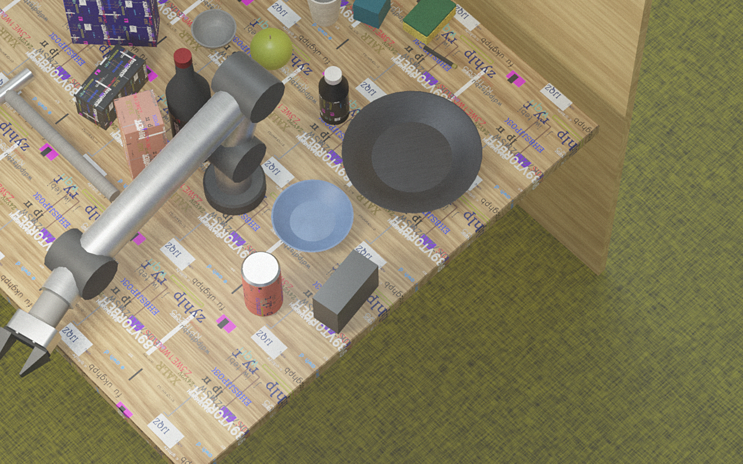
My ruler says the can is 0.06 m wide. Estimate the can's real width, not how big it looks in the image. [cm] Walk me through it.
Actual size: about 6.0 cm, as given
There's nothing to calculate: the width is 6.0 cm.
